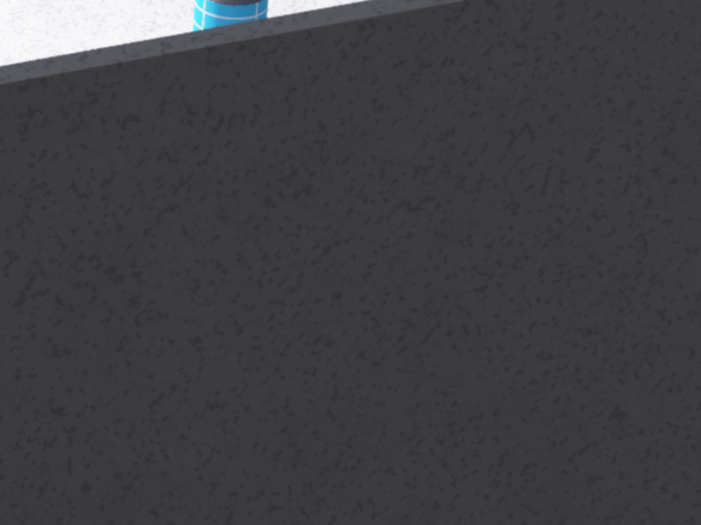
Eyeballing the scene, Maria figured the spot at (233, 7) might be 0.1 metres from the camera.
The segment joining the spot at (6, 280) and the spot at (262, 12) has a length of 0.9 metres.
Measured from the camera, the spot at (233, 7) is 3.9 metres away.
